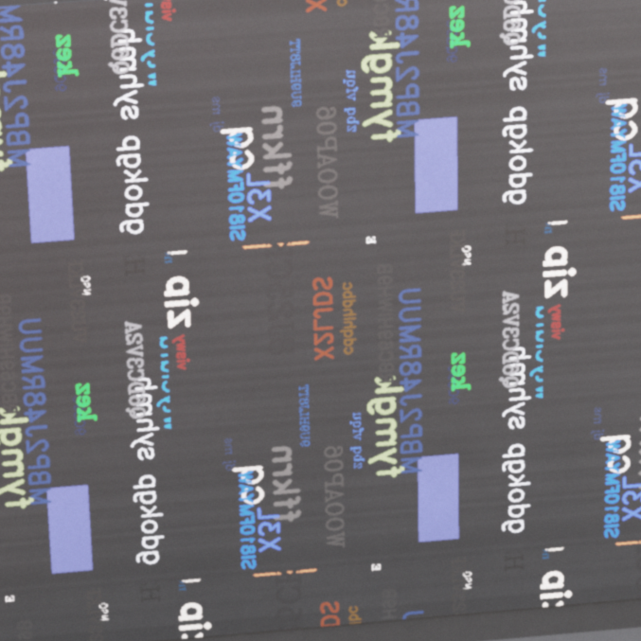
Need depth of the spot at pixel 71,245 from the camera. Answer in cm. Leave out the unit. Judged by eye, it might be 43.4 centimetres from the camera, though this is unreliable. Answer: 91.5
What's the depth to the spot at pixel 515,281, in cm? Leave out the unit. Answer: 93.5
